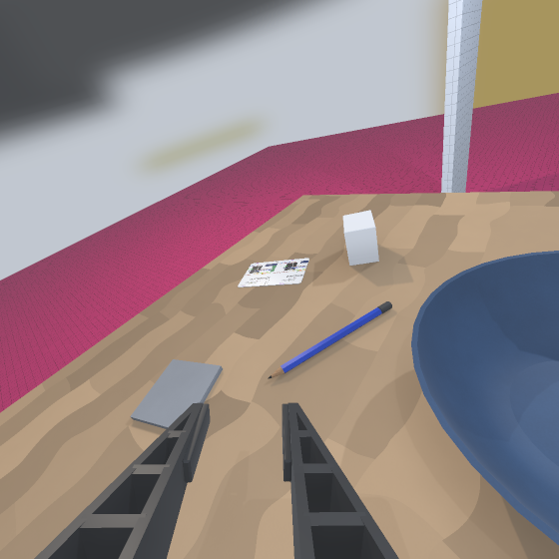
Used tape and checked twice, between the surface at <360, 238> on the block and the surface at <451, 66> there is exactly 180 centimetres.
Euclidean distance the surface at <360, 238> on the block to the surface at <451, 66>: 180 centimetres
